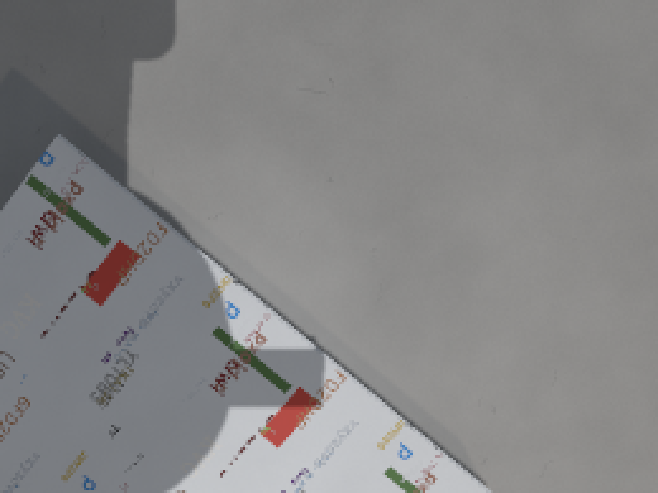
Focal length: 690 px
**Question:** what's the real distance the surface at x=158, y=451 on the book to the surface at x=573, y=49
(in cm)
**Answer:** about 17.5 cm

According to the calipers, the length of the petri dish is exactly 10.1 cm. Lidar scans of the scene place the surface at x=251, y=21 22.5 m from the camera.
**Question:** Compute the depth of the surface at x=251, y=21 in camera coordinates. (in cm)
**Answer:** Roughly 22.5 cm. The 22.5 m figure must have the wrong number or unit.

